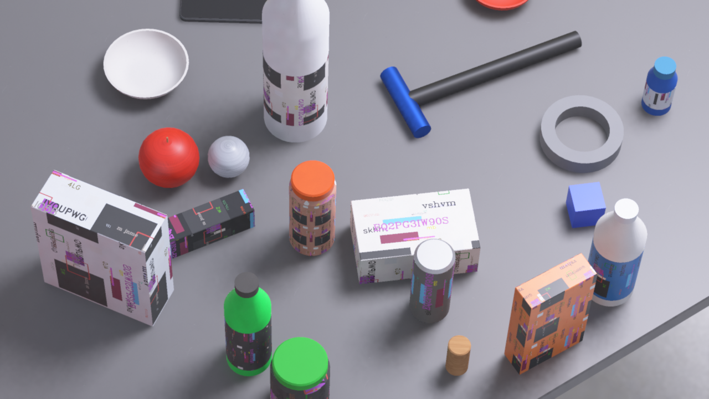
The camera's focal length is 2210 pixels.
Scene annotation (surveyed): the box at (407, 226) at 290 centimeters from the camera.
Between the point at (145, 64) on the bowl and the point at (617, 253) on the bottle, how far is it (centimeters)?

74 centimeters

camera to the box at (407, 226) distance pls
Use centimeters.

290 centimeters

